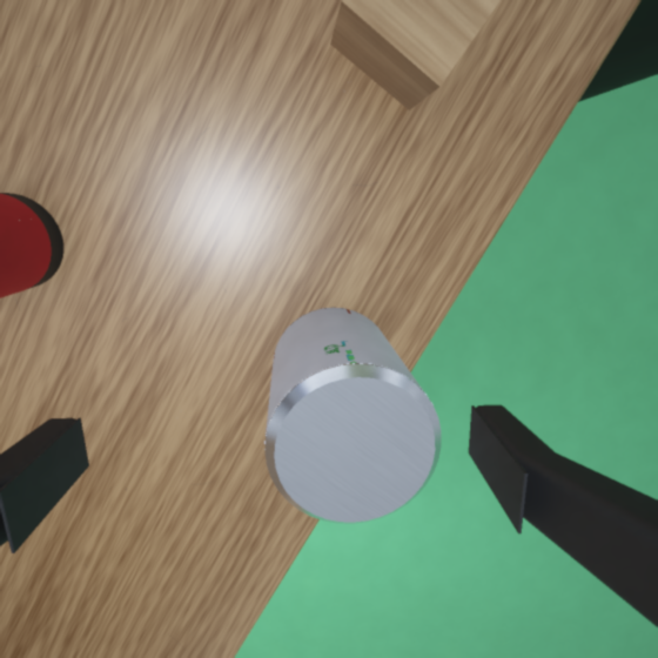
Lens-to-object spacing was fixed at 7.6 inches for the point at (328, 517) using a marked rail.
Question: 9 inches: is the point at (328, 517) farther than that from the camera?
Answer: no

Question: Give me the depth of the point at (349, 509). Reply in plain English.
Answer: 7.6 inches from the camera.

